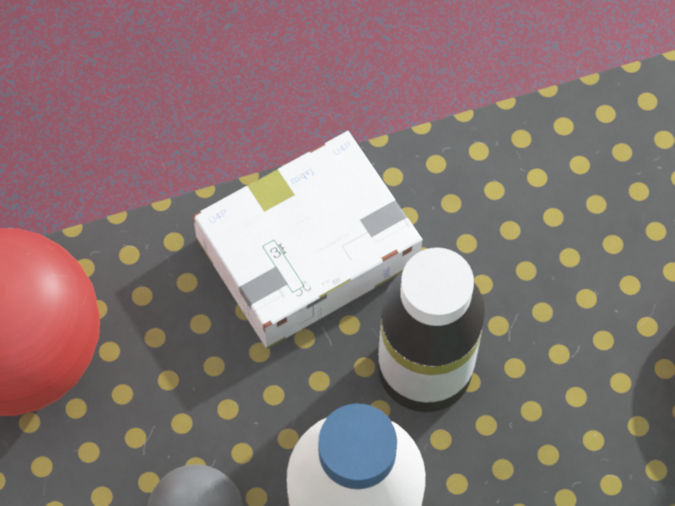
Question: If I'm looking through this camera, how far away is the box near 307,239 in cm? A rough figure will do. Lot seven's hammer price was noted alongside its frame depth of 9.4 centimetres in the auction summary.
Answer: Approx. 90 centimetres.

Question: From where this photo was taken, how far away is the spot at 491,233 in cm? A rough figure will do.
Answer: Approx. 94 centimetres.

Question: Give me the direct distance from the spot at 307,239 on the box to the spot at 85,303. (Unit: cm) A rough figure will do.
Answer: Approx. 11 centimetres.

